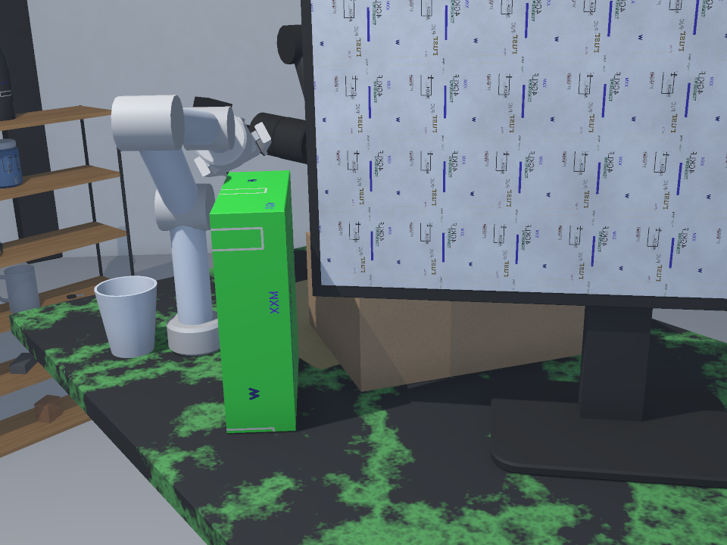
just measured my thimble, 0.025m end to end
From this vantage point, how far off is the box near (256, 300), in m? 0.761m
